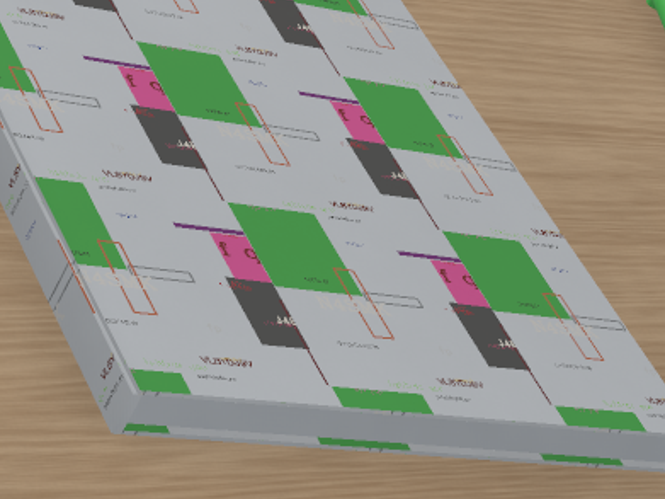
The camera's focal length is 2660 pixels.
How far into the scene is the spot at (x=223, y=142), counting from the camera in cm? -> 55.6 centimetres.
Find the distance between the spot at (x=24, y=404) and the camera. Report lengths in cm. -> 47.1 centimetres.
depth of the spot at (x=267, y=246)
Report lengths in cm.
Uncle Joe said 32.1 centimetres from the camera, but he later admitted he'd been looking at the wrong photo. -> 53 centimetres.
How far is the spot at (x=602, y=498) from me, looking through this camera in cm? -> 53.4 centimetres.
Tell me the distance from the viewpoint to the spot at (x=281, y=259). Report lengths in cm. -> 52.9 centimetres.
